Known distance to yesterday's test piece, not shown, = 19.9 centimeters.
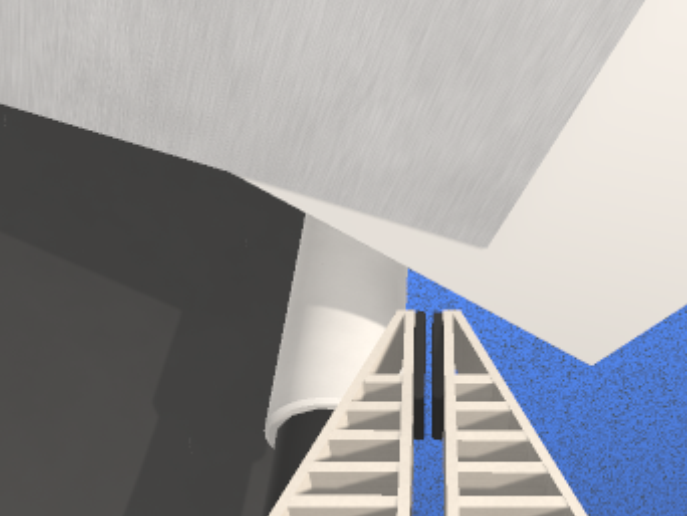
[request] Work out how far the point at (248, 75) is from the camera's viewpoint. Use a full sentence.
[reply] The range from the camera to the point at (248, 75) is 32 centimeters.
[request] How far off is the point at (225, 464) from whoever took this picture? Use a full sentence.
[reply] The distance from the camera to the point at (225, 464) is 59.1 centimeters.
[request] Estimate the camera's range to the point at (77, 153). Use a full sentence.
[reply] The point at (77, 153) sits 69.3 centimeters from the camera.
